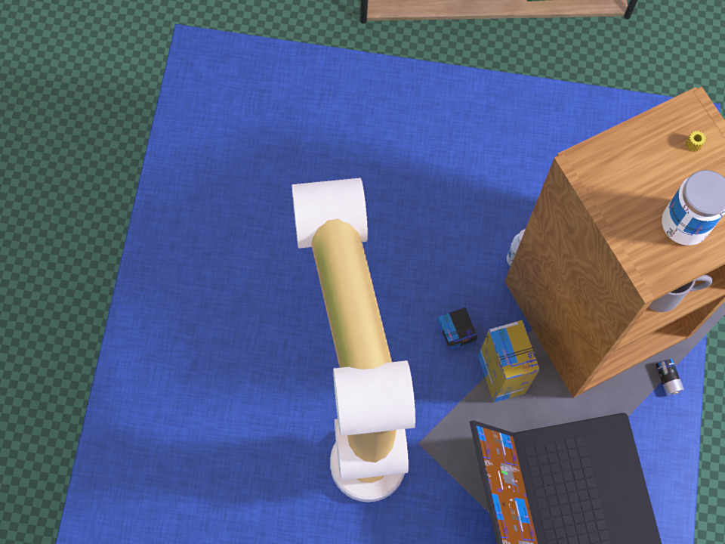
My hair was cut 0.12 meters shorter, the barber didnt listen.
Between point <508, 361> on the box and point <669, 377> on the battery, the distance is 0.35 meters.
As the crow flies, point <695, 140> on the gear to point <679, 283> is 0.23 meters.
